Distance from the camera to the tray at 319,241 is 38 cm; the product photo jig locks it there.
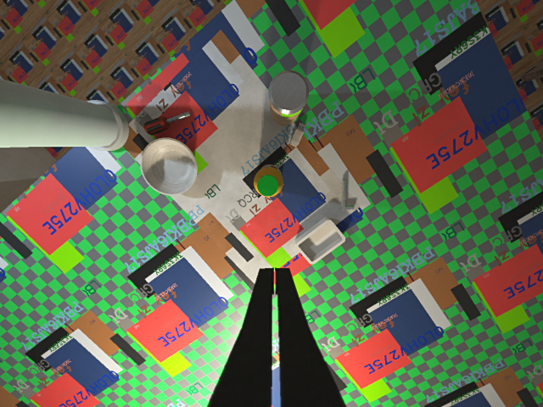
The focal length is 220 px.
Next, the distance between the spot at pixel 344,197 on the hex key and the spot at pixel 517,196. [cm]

Going straight from the spot at pixel 344,197 on the hex key to the spot at pixel 517,196 covers 28.4 cm.

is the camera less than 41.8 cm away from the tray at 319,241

Yes

